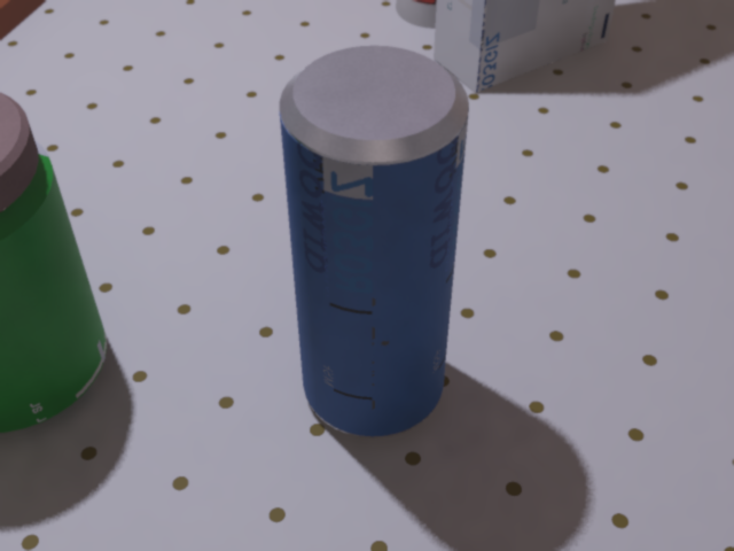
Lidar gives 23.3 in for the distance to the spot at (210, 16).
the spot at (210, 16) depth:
23.3 in
